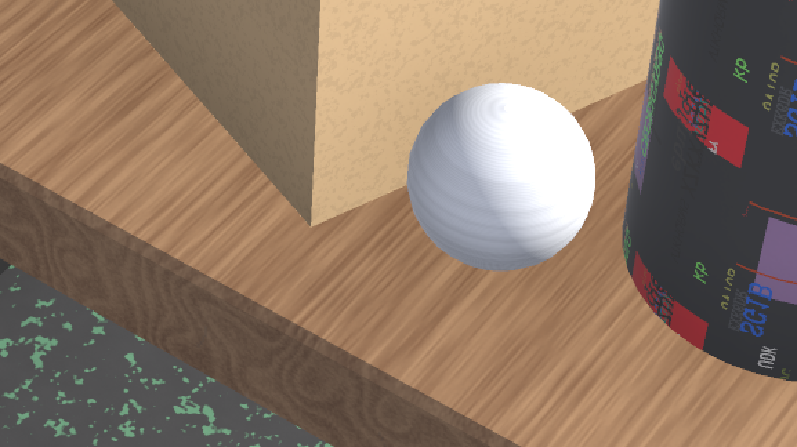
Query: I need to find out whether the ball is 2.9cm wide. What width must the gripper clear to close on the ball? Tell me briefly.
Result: 3.7cm or so.
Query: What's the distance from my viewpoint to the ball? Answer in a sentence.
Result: That's 47.8cm.
